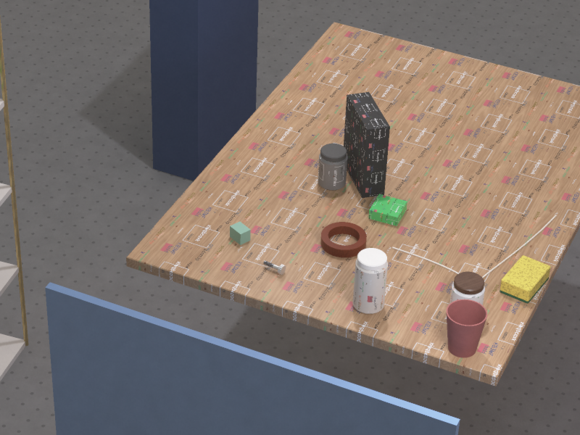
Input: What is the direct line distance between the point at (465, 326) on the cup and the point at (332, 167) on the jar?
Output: 0.68 m
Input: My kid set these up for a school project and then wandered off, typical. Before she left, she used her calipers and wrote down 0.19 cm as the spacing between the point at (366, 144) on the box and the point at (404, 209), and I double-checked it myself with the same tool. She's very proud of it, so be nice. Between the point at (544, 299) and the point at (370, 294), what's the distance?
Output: 1.46 m
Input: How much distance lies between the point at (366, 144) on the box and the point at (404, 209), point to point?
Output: It looks closer to 0.19 m, so I'd double-check that 0.19 cm.
